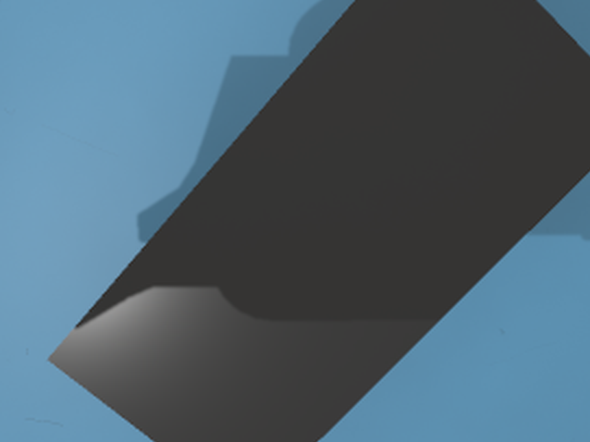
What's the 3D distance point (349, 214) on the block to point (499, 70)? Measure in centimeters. 4.2 centimetres
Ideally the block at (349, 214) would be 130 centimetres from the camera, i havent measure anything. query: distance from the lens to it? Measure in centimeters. 17.2 centimetres
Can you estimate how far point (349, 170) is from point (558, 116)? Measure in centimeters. 4.4 centimetres
